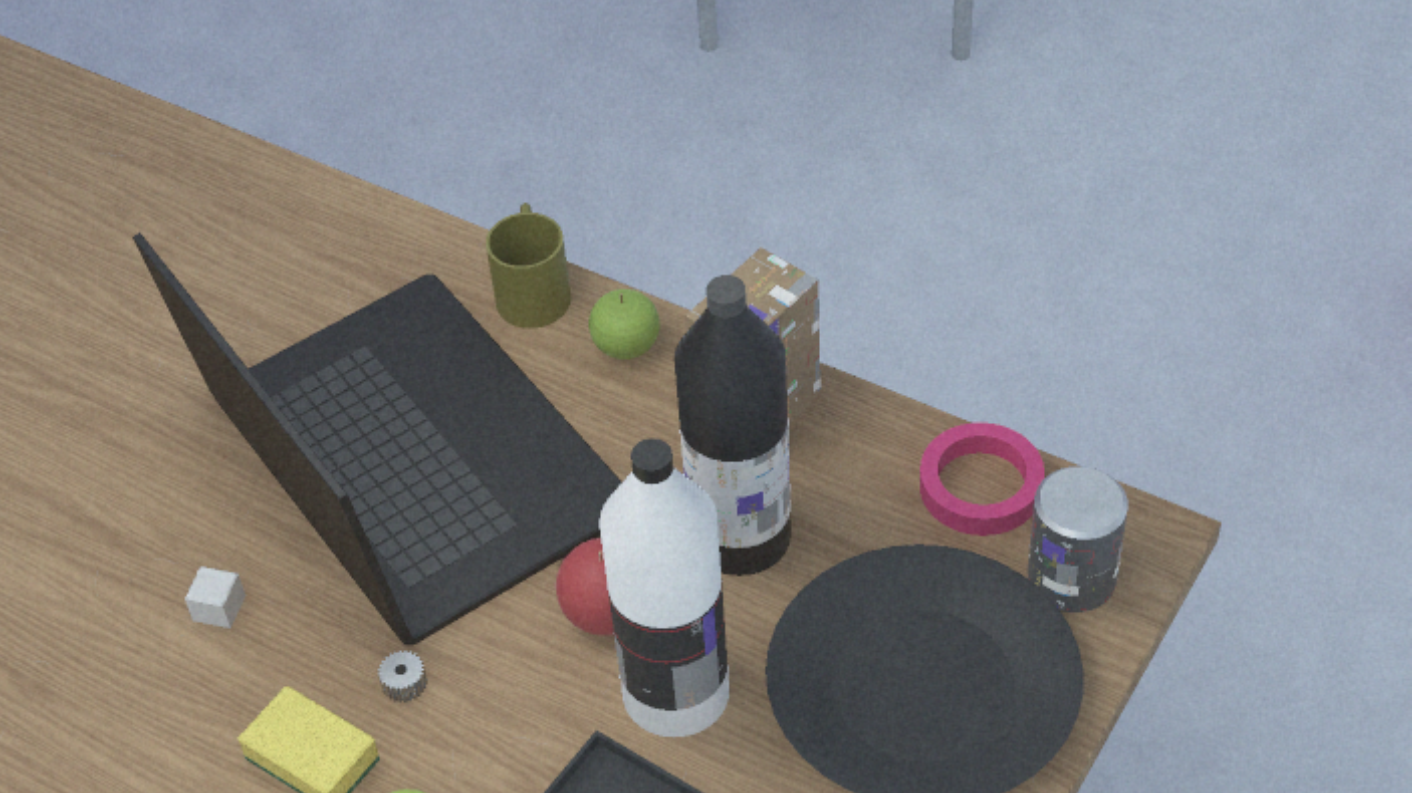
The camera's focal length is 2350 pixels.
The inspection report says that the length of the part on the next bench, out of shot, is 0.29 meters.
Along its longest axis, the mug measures 0.11 meters.
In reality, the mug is 0.07 meters wide.
